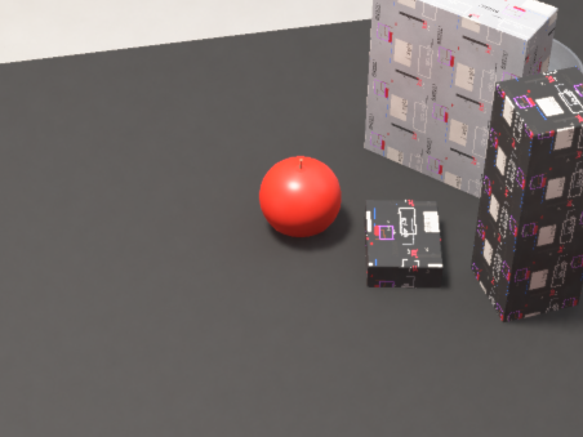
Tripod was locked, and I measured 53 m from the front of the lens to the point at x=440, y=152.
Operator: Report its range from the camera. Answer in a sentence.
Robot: That 53 m doesn't fit this picture. I'd estimate 52.6 in.
